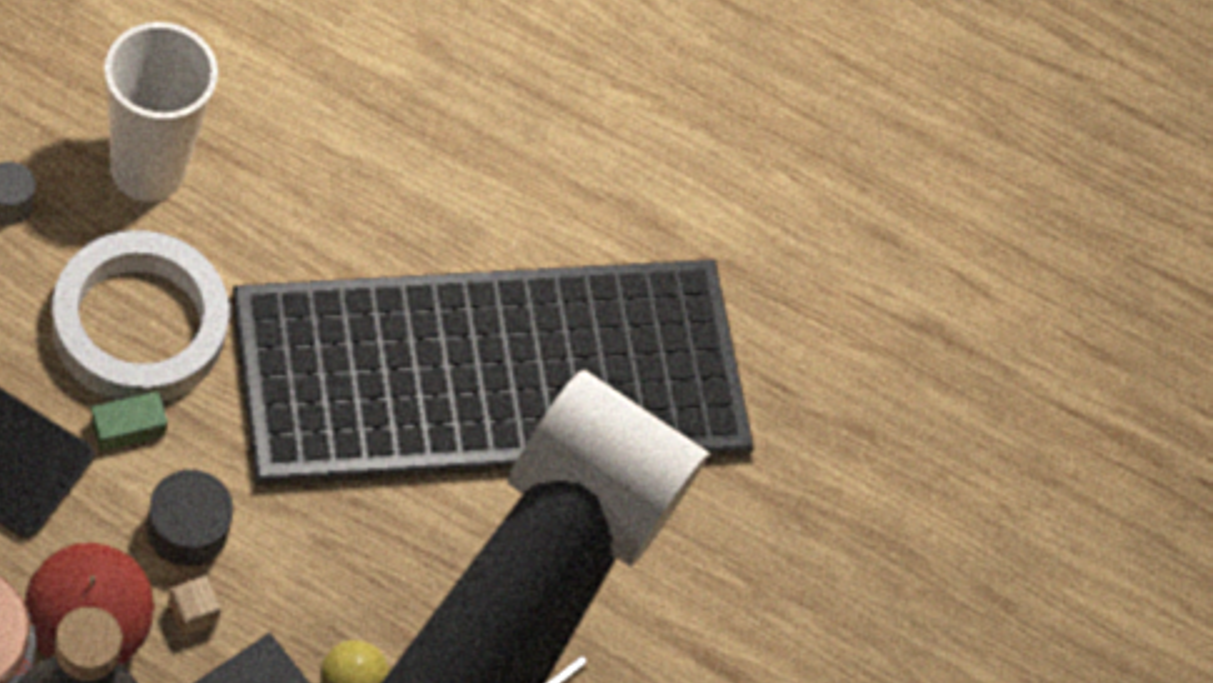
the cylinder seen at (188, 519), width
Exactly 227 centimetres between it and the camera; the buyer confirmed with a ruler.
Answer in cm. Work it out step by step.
Depth = 227.0 cm, as given
Endpoints: (148, 519), (231, 519)
Apparent size = 231 - 148 = 83 px
Focal length ≈ 3160 px
Physical size = depth · apparent size / focal length = 227.0 · 83 / 3160 = 6.0 cm
